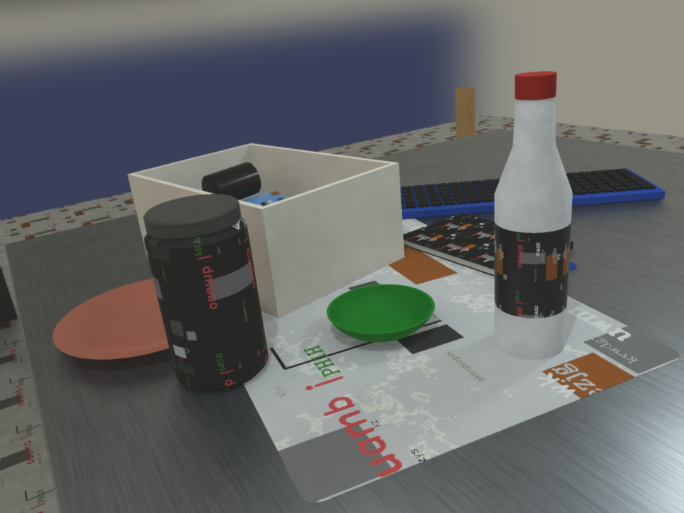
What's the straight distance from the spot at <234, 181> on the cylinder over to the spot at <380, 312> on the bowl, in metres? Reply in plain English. Measured point to point, the spot at <234, 181> on the cylinder and the spot at <380, 312> on the bowl are 0.293 m apart.
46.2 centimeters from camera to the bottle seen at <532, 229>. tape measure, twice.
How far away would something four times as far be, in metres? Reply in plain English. That would be 1.848 m.
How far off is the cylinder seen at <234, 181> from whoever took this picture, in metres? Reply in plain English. Measured from the camera, the cylinder seen at <234, 181> is 0.776 m away.
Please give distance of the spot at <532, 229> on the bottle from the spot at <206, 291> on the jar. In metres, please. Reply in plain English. As the crow flies, the spot at <532, 229> on the bottle to the spot at <206, 291> on the jar is 0.259 m.
